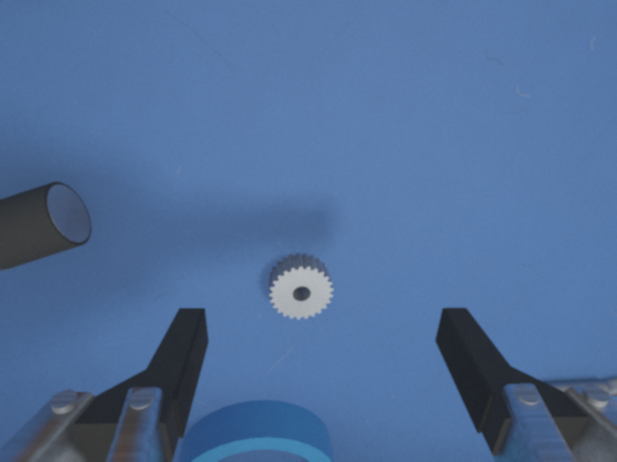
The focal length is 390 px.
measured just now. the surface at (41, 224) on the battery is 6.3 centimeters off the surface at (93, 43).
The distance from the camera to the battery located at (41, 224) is 13.2 centimeters.
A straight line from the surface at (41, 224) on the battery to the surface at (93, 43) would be 6.3 centimeters long.
